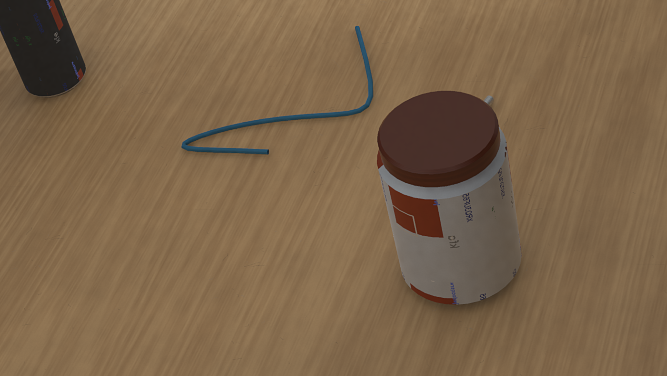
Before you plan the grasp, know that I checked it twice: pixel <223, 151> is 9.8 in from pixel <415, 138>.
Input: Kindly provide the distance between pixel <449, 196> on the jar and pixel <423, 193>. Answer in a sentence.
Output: I get 0.6 in.
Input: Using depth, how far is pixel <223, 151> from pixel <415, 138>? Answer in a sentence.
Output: It comes to 9.8 in.
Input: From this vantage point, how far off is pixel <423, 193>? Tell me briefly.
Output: Depth: 33 in.
